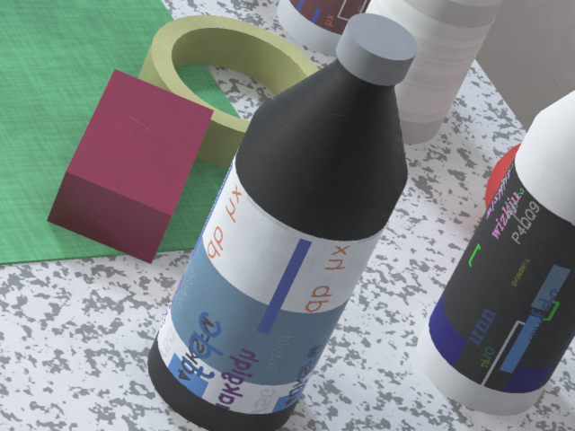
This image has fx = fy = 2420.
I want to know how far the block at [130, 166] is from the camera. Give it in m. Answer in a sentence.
Relative to the camera, the block at [130, 166] sits at a depth of 1.117 metres.
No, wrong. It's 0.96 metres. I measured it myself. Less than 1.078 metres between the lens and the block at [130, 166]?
Yep
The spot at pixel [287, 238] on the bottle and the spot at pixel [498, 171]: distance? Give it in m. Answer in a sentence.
The distance from the spot at pixel [287, 238] on the bottle to the spot at pixel [498, 171] is 0.218 metres.
